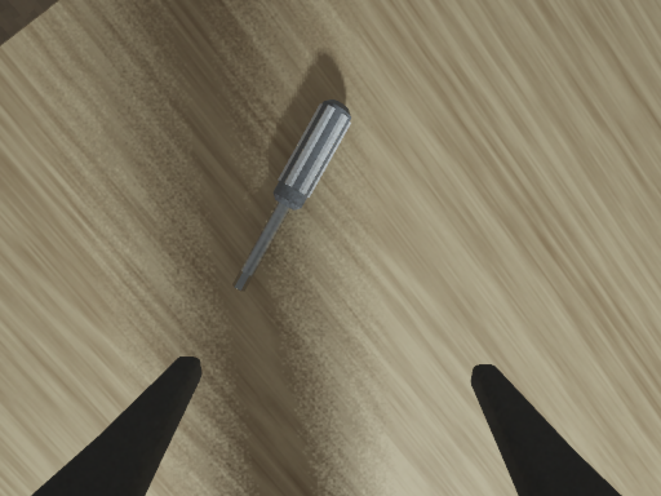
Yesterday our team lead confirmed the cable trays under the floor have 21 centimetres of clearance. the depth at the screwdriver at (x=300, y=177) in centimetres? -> About 21.3 centimeters from the camera.
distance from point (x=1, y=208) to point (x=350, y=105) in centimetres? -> Straight line: 19.7 centimeters.
